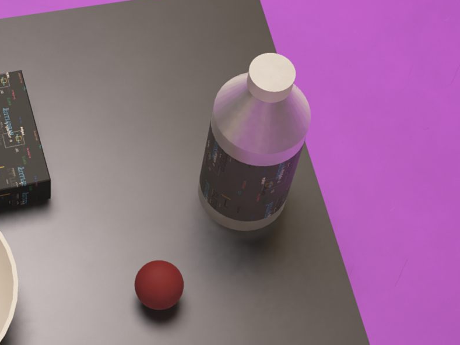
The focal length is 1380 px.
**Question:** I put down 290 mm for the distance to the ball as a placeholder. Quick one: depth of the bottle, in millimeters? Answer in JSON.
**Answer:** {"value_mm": 911}

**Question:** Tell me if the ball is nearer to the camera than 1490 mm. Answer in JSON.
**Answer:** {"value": true}

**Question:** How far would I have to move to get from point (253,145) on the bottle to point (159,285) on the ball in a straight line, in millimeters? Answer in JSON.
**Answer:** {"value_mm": 120}

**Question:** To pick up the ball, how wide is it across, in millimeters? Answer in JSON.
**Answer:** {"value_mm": 33}

